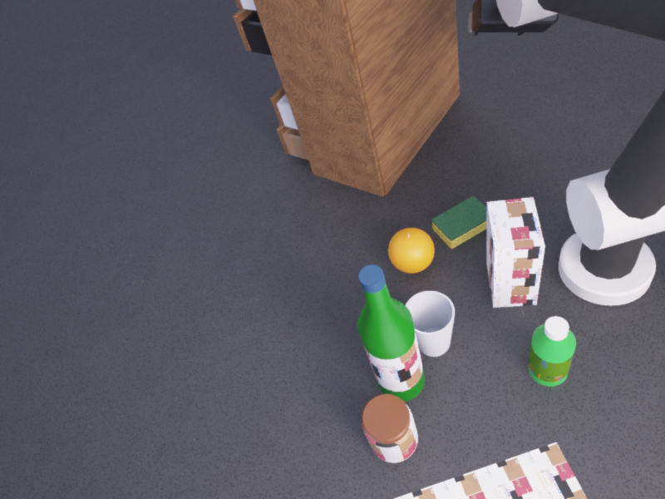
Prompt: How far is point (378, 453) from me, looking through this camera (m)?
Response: 0.772 meters

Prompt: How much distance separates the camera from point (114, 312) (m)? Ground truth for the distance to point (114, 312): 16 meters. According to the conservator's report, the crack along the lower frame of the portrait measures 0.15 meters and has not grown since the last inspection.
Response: 16 meters can't be right. It looks like about 1.094 meters.

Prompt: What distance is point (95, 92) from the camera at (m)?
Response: 1.667 meters

